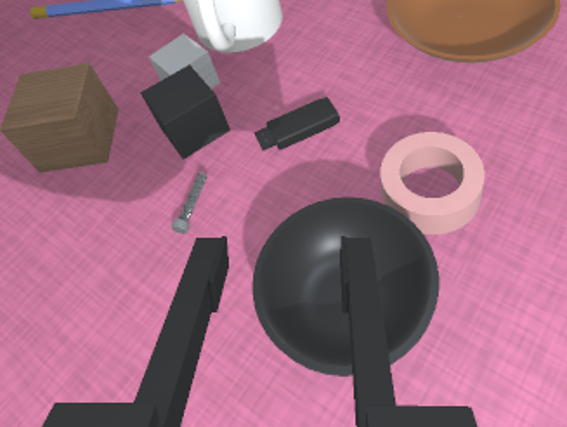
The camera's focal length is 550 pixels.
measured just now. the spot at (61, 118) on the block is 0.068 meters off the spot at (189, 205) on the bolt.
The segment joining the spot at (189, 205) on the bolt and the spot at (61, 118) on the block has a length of 0.068 meters.
